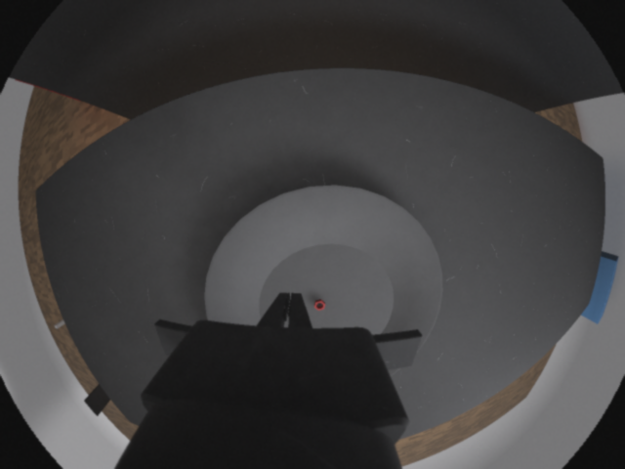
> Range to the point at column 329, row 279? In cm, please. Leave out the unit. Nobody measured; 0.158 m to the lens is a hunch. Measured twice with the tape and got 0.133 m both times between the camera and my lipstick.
20.2
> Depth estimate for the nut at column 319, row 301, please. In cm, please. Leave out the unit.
20
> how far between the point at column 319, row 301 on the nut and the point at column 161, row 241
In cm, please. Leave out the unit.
18.1
